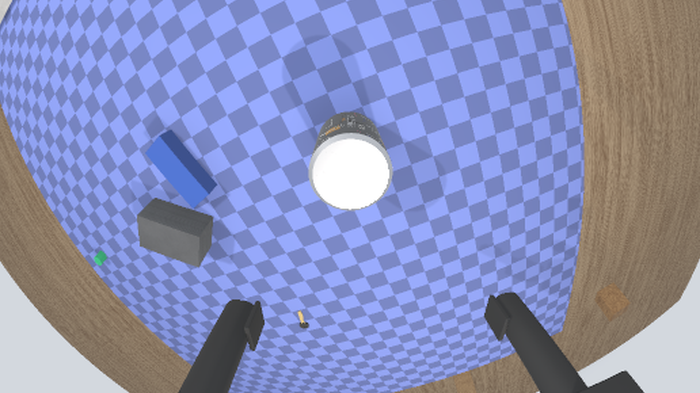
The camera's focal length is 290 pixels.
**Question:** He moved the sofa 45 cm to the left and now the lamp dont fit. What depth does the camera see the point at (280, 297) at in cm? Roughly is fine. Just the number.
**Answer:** 47

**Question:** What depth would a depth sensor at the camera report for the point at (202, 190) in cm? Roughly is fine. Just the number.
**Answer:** 34

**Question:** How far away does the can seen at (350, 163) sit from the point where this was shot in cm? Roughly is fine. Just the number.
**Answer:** 24

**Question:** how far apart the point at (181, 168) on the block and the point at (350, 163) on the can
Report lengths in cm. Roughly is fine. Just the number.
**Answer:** 23

